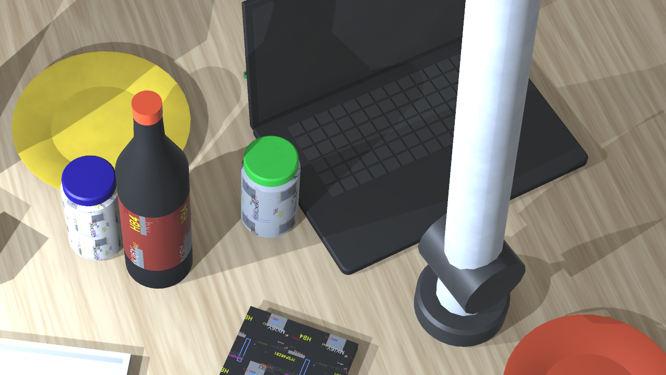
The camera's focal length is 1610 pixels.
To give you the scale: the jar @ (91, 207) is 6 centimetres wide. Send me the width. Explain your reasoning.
Physical size = 6.0 cm (from the question)
Answer: 6.0 cm
